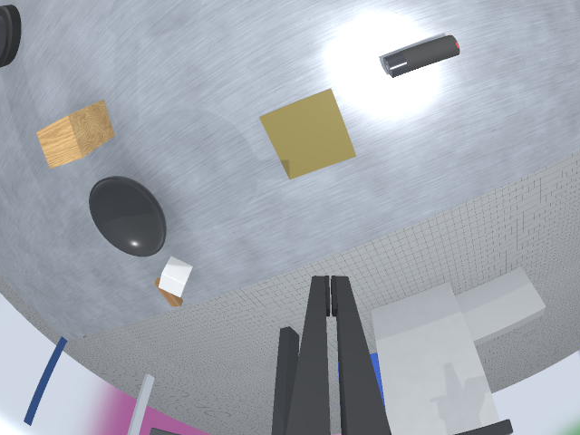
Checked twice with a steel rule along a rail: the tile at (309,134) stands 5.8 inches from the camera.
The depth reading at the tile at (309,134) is 5.8 inches.
